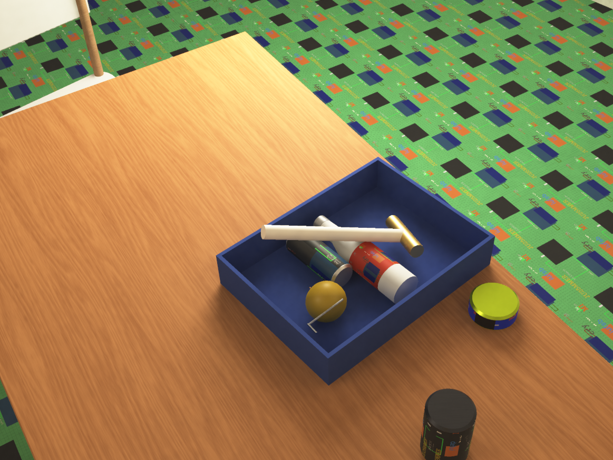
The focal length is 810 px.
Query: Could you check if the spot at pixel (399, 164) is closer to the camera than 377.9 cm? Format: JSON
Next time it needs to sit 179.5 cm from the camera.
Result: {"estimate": true}
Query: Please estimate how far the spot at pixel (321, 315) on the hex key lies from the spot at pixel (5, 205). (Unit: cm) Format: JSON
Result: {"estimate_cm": 73.6}
